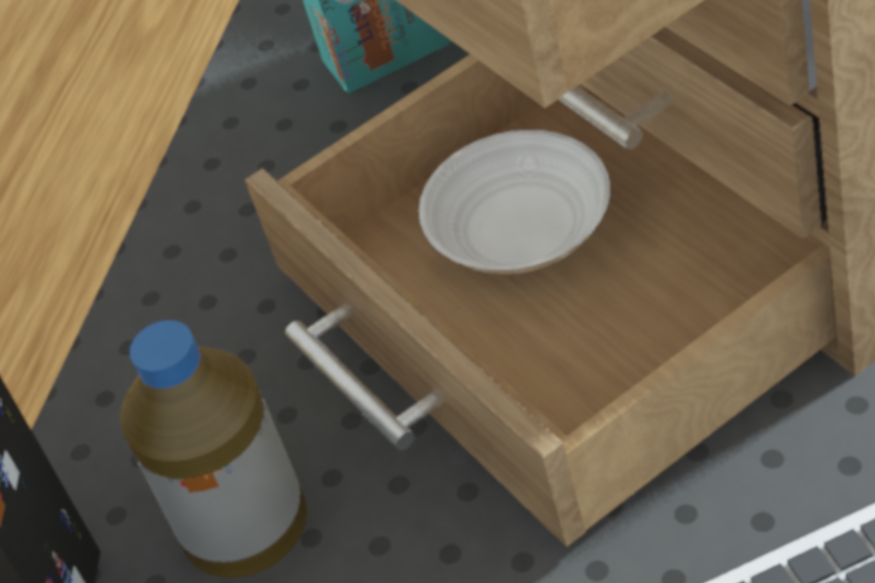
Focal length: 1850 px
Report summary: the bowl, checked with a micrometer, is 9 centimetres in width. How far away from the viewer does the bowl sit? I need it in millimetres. 902
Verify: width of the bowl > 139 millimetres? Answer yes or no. No
